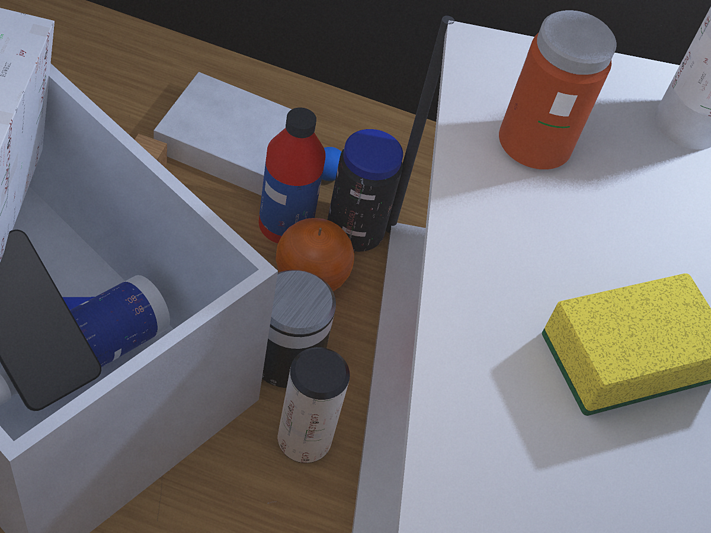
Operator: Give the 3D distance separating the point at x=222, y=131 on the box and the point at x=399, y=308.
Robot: The distance is about 0.294 m.
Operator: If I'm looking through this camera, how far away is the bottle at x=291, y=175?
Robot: About 1.075 m from the camera.
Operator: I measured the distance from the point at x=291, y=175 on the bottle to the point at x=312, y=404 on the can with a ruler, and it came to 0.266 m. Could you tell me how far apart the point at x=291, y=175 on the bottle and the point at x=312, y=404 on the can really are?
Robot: The stated value is 0.266 m.
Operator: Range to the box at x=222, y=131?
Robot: Depth: 1.206 m.
